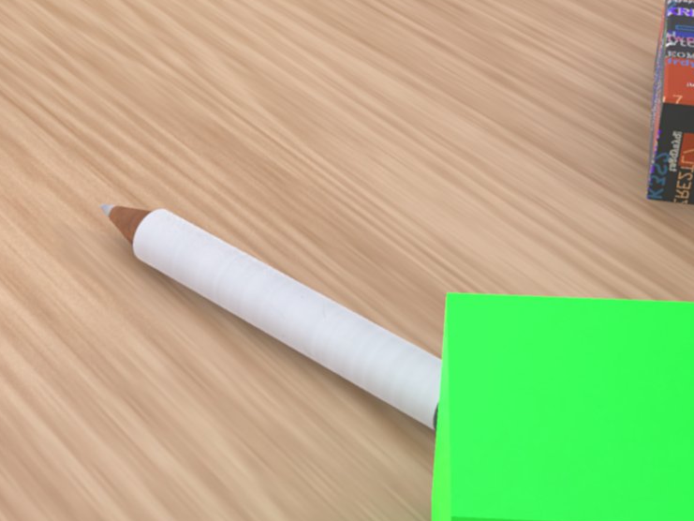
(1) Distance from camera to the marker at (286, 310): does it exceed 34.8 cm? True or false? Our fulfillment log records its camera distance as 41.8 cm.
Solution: True.
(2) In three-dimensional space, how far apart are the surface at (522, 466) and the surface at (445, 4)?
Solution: It comes to 34.8 cm.
